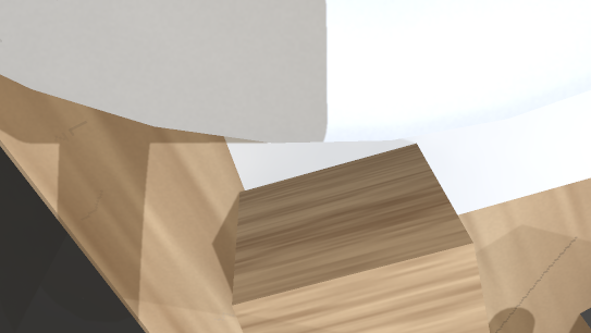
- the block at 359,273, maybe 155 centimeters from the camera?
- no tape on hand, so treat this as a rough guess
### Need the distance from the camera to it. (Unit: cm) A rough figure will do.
9 centimeters

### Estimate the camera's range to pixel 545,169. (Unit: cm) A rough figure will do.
12 centimeters

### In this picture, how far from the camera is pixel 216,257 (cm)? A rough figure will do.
13 centimeters

